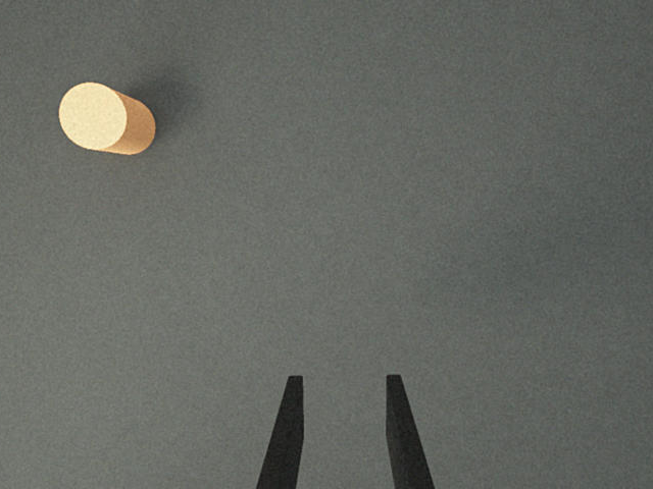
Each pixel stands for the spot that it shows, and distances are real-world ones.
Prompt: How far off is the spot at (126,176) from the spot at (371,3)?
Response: ~13.7 centimetres

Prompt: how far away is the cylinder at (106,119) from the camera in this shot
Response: ~18.1 centimetres

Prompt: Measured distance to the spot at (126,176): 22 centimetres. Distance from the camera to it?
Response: 22 centimetres

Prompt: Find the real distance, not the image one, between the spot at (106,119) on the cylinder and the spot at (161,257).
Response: ~6.9 centimetres

